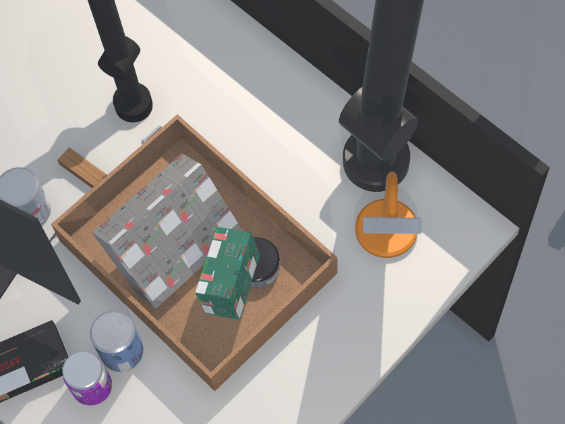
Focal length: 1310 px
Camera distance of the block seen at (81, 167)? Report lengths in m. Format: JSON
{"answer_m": 2.36}

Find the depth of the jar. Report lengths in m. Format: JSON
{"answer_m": 2.13}

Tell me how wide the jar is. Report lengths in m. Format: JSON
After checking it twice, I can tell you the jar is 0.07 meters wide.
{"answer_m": 0.07}

